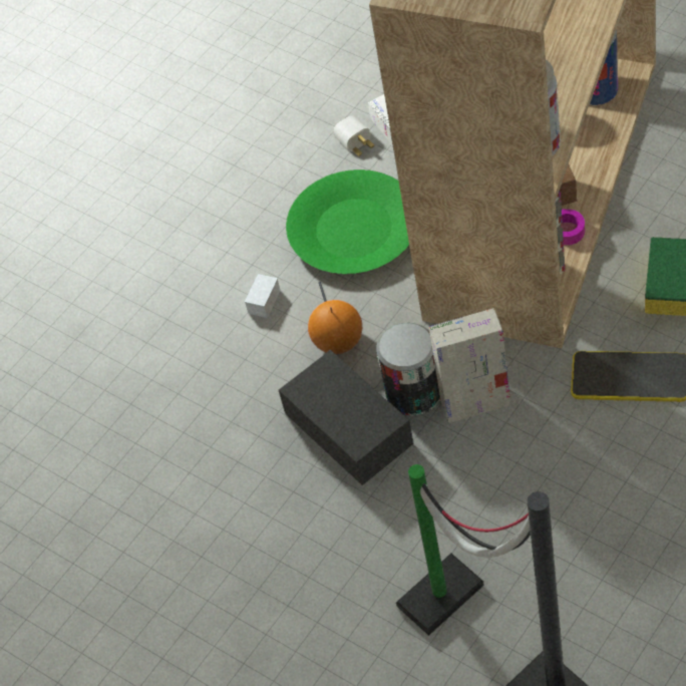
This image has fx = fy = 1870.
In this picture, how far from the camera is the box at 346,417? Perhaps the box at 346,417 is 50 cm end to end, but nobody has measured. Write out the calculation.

Physical span ≈ 16.5 cm
Edges: (300, 373), (393, 459)
Apparent span = √((393 - 300)² + (459 - 373)²) = 127 px
Distance from the camera = focal length × physical span / apparent span = 1870 × 16.5 / 127 = 243.0 cm
